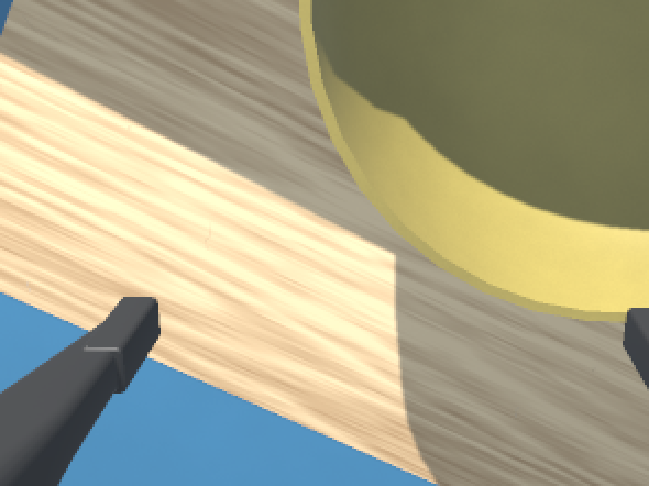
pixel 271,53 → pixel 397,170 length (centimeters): 7
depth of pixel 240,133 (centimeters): 26
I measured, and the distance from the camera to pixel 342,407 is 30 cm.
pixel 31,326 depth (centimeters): 30
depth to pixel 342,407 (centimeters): 30
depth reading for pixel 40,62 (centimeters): 26
